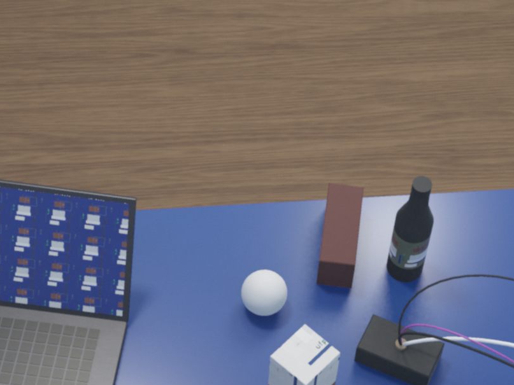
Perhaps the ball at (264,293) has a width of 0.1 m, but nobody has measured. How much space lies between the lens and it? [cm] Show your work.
Real size ~ 7.0 cm
Edges: (241, 292), (286, 292)
Size in pixels = 286 - 241 = 45 px
Focal length ~ 1420 px
Distance from the camera = focal length * real size / size in pixels = 1420 * 7.0 / 45 = 220.9 cm
